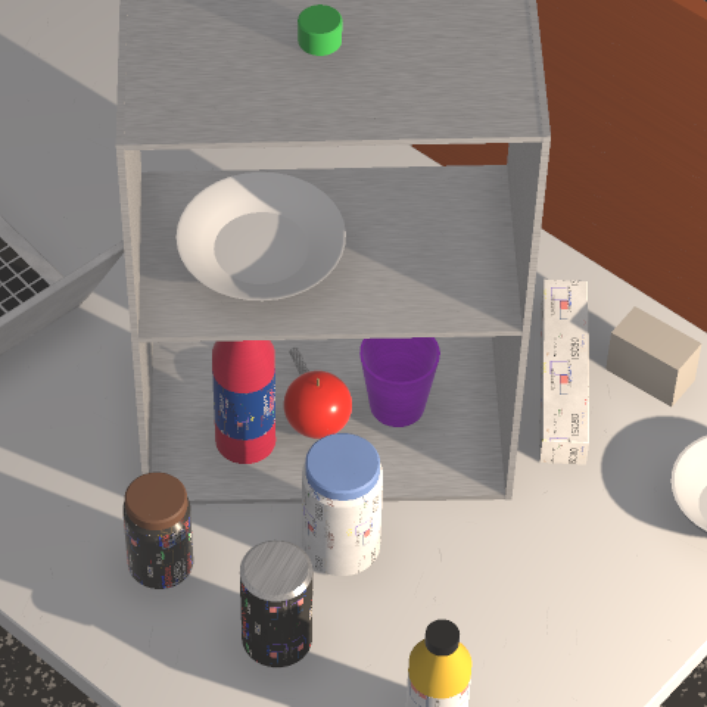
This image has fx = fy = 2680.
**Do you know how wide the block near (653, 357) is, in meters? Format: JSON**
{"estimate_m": 0.07}

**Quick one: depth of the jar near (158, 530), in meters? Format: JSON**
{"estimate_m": 2.48}

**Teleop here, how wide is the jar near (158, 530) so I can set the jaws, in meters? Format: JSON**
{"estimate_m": 0.06}

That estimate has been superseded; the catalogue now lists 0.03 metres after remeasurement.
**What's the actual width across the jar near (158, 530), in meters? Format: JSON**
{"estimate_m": 0.03}

